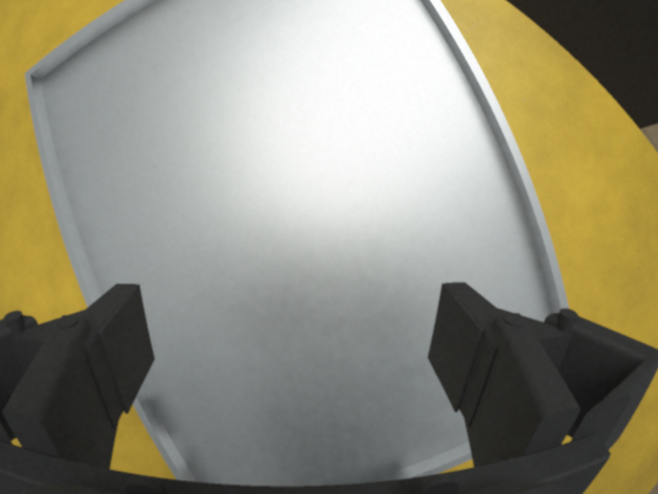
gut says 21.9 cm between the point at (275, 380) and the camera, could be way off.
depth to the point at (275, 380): 17.1 cm
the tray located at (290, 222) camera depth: 16.6 cm
